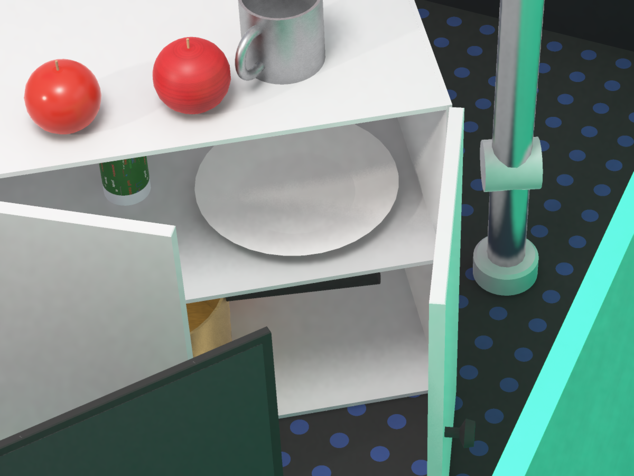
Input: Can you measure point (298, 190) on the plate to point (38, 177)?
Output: 0.28 meters
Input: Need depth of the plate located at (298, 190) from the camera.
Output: 1.9 meters
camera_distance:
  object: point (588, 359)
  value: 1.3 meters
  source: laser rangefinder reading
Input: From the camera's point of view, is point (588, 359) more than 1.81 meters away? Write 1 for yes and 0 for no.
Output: 0
